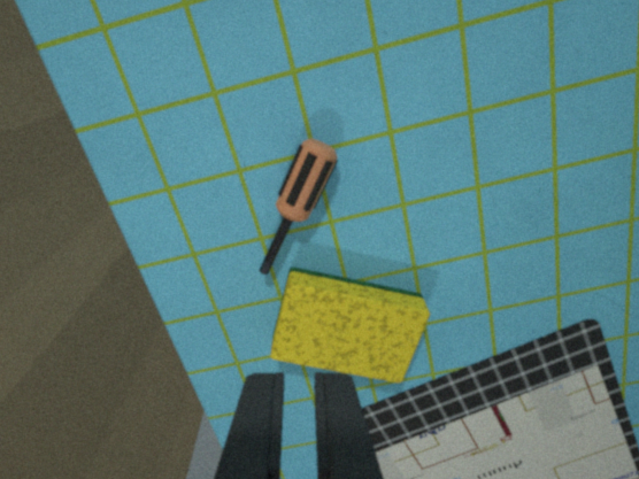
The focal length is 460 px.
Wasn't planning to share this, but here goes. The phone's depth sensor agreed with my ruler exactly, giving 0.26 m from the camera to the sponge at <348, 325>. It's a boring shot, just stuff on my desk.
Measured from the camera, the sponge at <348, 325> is 0.26 m away.
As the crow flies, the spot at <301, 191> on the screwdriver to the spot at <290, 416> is 0.17 m.
